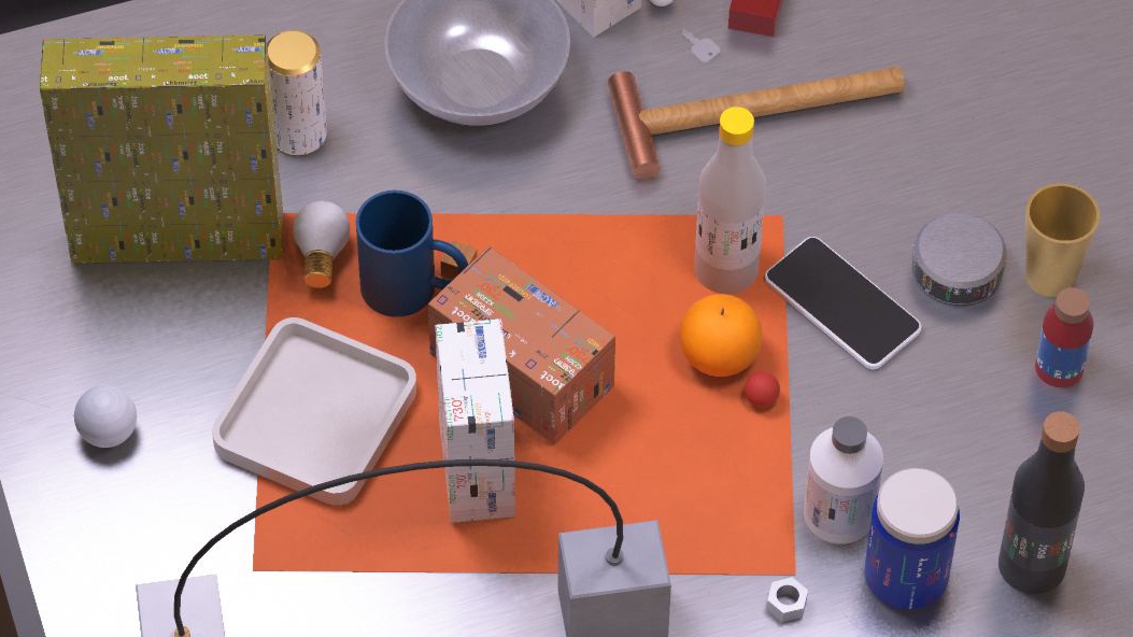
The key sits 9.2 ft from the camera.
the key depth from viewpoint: 9.2 ft.
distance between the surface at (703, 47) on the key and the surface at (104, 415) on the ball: 1.8 ft.
